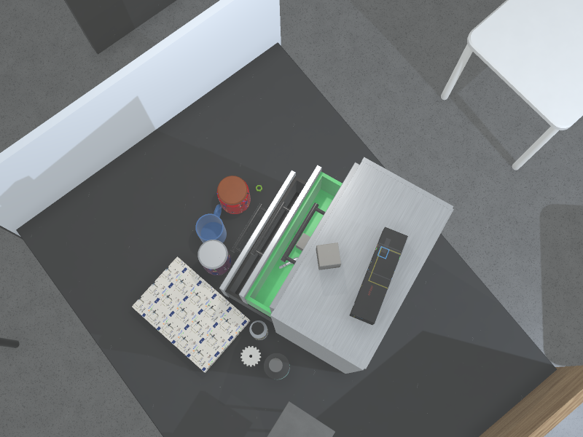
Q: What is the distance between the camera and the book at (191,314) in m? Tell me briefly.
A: 1.78 m.
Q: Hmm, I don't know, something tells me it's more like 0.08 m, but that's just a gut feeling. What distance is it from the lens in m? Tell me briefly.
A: That's 1.78 m.
